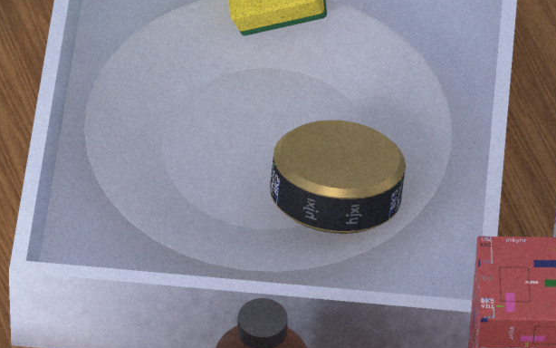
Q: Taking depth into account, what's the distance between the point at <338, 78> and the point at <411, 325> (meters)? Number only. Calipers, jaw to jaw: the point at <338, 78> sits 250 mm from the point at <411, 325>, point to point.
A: 0.25
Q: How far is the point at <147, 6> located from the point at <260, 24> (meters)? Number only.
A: 0.09
